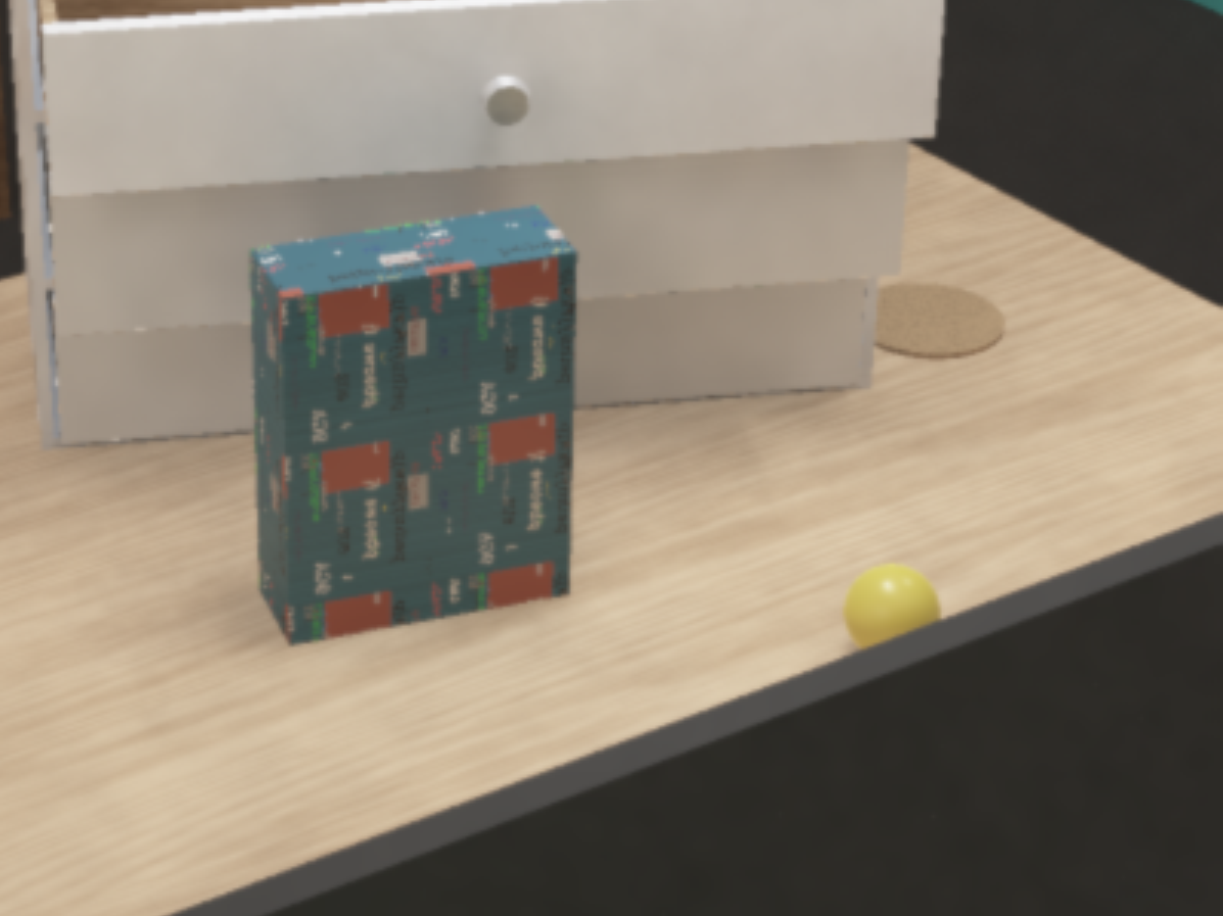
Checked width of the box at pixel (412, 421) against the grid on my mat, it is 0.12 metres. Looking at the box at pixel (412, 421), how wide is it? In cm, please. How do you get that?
Physical span ≈ 12.0 cm (your figure)
There's nothing to calculate: the width is 12.0 cm.
